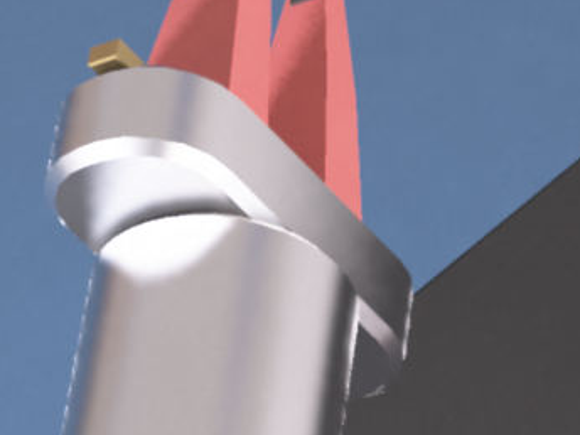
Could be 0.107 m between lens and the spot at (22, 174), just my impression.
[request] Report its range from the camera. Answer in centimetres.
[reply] 224.2
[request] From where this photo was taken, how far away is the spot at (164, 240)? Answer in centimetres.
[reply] 91.2
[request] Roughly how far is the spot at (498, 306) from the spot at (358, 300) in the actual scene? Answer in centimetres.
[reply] 32.3
